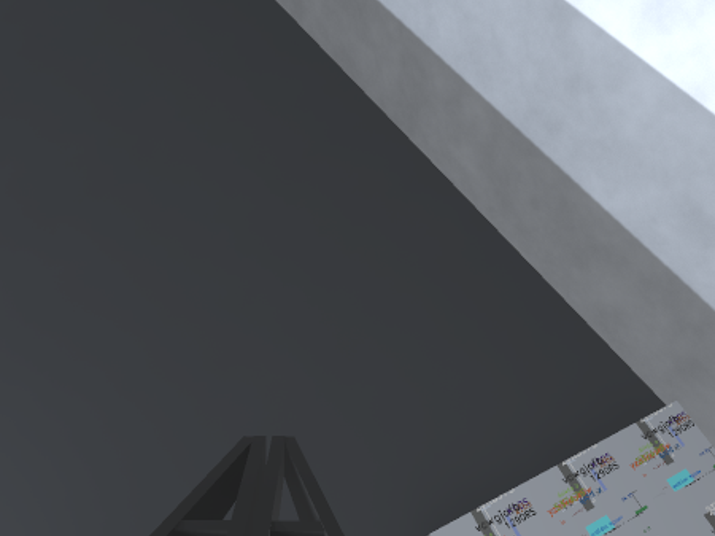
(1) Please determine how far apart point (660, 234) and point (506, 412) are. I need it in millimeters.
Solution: approximately 280 mm
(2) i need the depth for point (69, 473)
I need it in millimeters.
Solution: approximately 315 mm
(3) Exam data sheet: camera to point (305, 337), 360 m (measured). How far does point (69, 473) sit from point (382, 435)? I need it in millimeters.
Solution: approximately 157 mm
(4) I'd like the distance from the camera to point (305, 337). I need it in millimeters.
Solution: It looks closer to 364 mm, so I'd double-check that 360 m.
